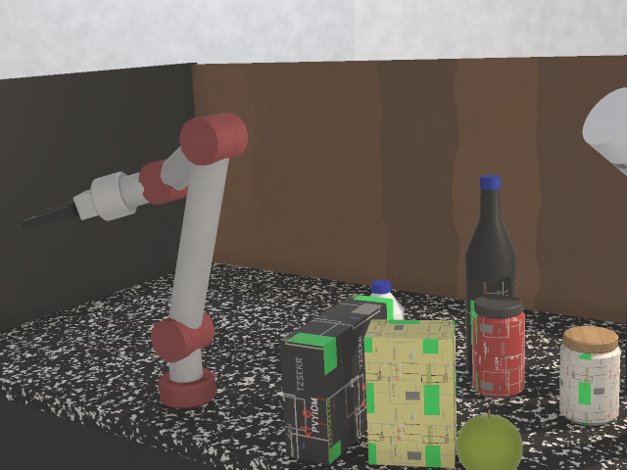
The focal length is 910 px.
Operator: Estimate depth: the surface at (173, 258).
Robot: 81 inches
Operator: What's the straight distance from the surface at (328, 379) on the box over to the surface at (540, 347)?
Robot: 20 inches
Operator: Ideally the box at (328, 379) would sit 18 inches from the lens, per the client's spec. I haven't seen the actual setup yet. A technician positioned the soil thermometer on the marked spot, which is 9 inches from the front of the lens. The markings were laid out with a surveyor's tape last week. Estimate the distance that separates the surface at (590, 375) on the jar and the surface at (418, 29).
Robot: 97 inches
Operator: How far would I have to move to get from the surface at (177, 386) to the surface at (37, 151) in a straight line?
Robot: 26 inches
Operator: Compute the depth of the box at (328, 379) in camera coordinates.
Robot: 44 inches
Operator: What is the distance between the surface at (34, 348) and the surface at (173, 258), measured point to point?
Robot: 20 inches
